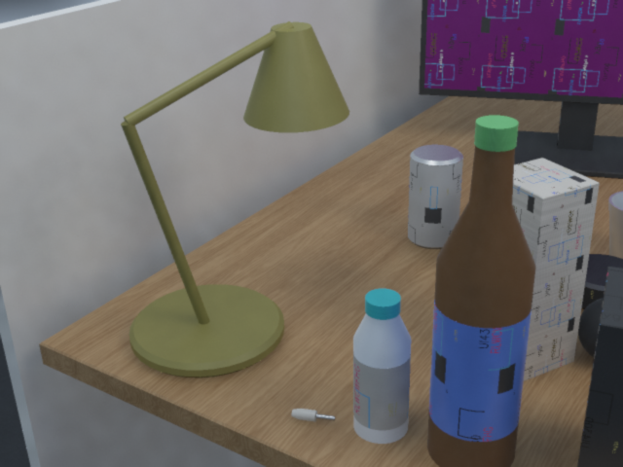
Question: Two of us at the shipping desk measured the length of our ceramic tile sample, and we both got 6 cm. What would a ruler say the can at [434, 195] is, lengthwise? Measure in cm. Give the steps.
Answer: Distance from the camera ≈ 105.1 cm
Endpoints: (433, 248), (437, 145)
Apparent size = √((437 − 433)² + (248 − 145)²) = 103 px
Focal length ≈ 820 px
Actual size = distance from the camera × apparent size / focal length = 105.1 × 103 / 820 = 13.2 cm
